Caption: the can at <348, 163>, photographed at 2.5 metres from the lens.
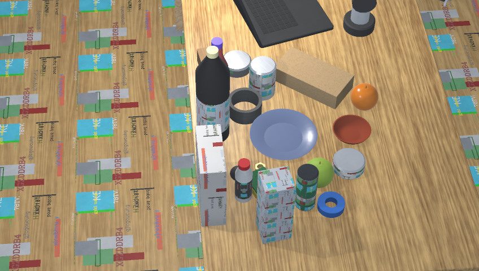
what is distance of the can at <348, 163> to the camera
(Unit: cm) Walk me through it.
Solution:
Depth: about 250.0 cm (given)
There's nothing to calculate: the depth is 250.0 cm.
